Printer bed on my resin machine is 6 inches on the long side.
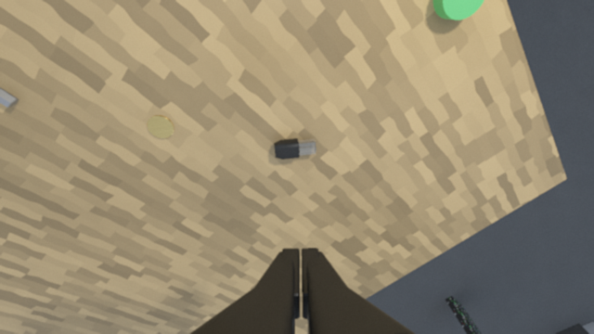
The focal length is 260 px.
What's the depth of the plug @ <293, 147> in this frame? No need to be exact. Approximately 9 inches.
